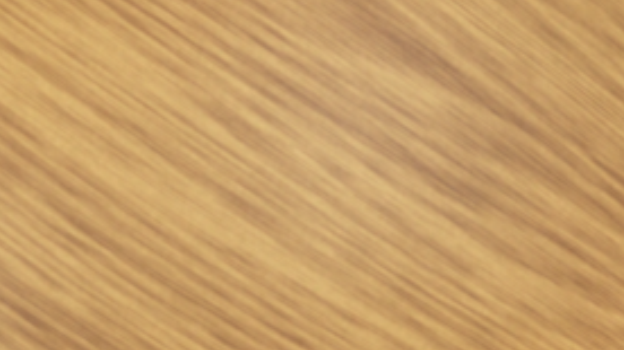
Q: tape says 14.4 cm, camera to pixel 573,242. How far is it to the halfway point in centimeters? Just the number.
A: 7.2
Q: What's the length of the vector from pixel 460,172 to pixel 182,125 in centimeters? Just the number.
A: 5.7
